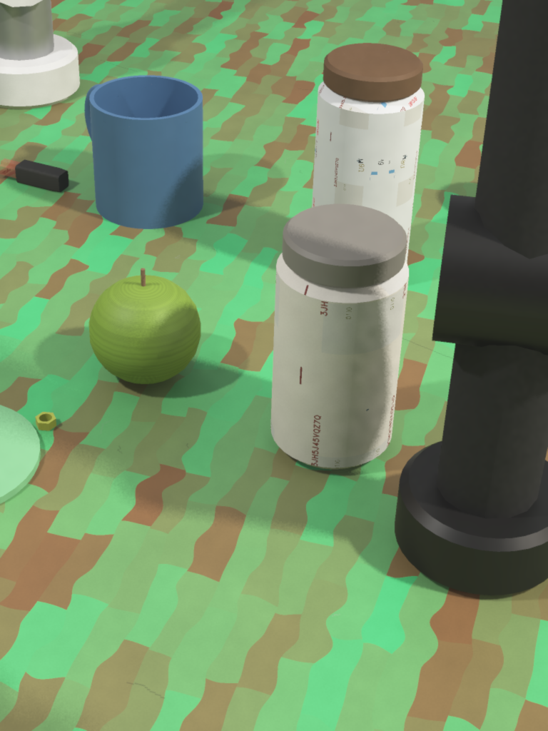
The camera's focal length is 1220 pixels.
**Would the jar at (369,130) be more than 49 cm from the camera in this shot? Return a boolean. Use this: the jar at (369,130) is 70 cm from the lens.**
True

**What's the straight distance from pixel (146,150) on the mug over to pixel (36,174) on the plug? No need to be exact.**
11 cm

